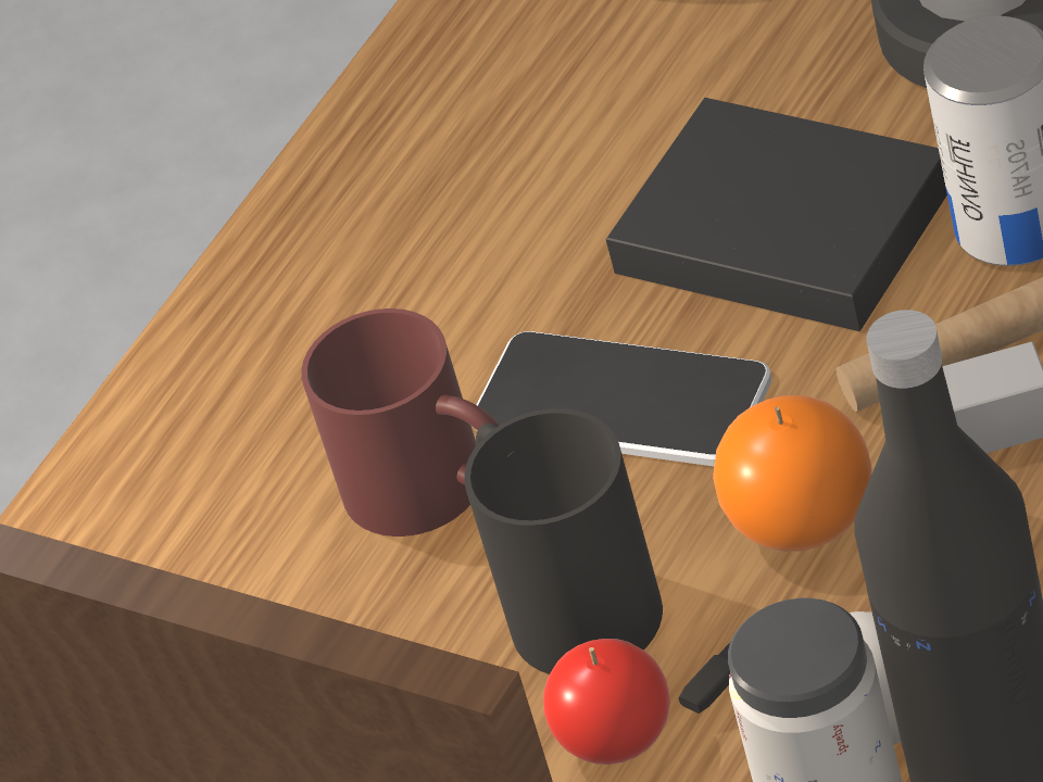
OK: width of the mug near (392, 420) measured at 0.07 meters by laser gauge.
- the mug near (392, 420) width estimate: 0.07 meters
